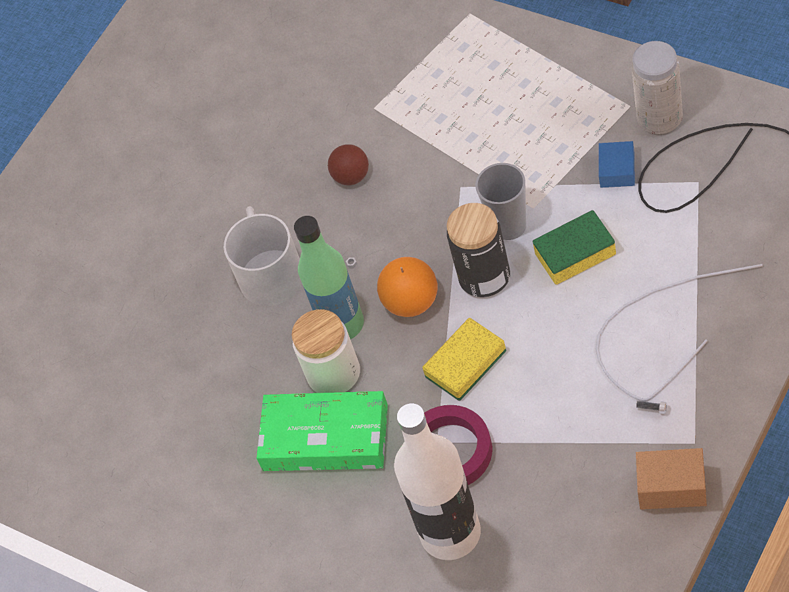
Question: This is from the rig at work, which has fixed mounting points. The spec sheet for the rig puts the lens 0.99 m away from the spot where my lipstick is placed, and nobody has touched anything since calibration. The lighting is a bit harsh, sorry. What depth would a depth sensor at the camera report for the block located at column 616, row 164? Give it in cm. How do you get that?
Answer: Real size ~ 4.6 cm
Edges: (599, 164), (634, 164)
Size in pixels = 634 - 599 = 35 px
Focal length ~ 1940 px
Depth = focal length * real size / size in pixels = 1940 * 4.6 / 35 = 255.0 cm
